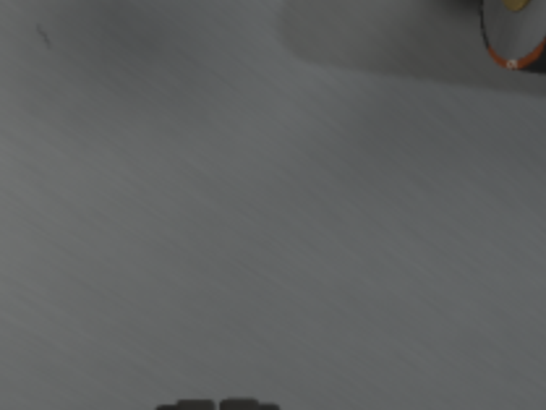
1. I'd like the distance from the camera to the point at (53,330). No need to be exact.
22 cm
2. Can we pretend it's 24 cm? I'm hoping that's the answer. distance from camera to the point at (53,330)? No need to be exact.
22 cm
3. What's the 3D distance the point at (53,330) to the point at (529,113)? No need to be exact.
12 cm
